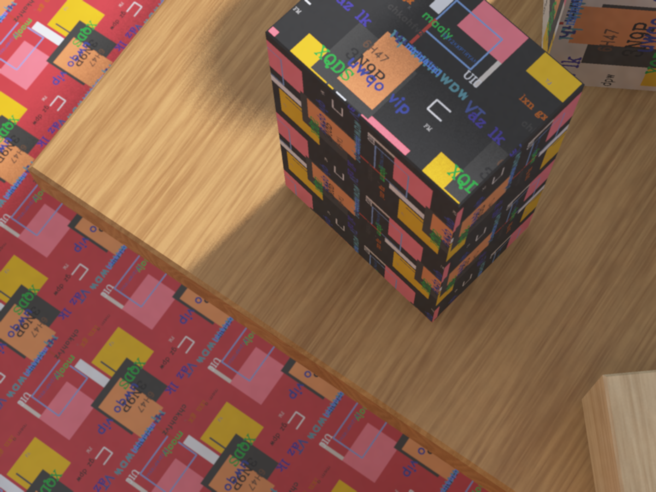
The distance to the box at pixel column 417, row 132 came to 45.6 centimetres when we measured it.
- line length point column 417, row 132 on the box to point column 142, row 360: 107.3 centimetres.
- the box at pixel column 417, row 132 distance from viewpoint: 45.6 centimetres.
